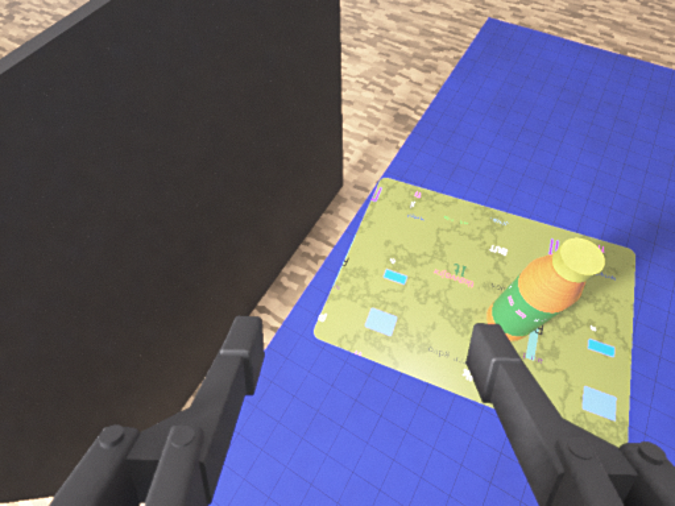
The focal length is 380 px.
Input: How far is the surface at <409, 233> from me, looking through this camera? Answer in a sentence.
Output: The distance from the camera to the surface at <409, 233> is 45.2 cm.
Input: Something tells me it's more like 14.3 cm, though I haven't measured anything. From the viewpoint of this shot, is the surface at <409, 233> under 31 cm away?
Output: nope
